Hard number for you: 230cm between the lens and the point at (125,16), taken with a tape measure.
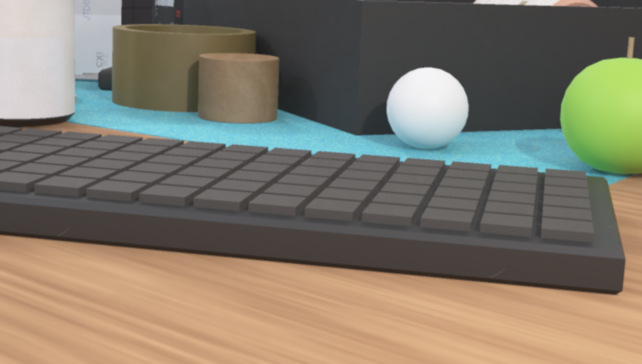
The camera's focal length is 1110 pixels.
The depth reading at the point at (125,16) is 230cm.
